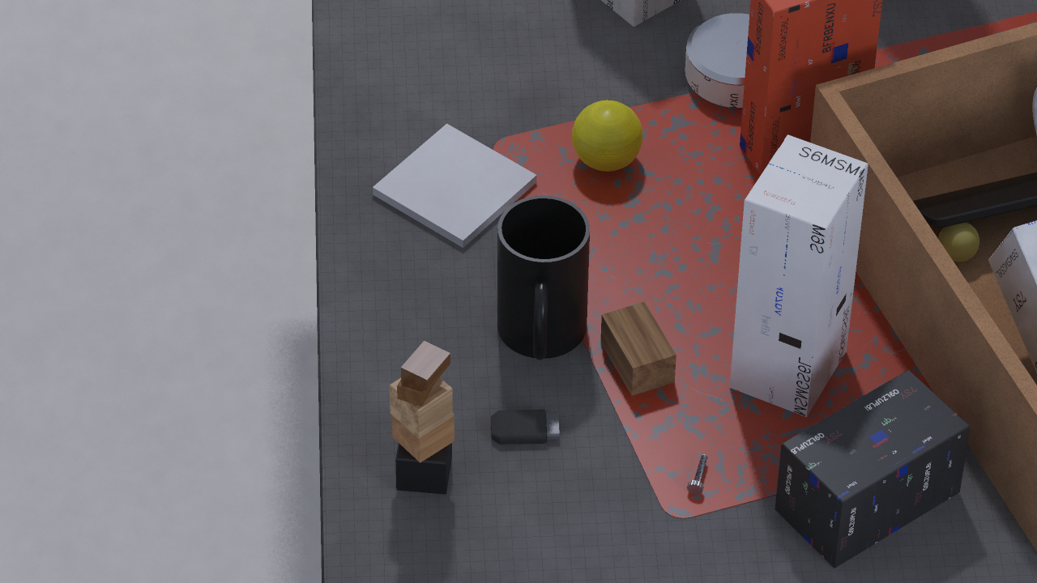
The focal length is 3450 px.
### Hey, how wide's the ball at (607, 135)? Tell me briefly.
Just about 0.06 metres.

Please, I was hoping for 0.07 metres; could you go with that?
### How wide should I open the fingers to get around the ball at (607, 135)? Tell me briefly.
Close to 0.06 metres.

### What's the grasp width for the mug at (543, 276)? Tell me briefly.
Maybe 0.07 metres.

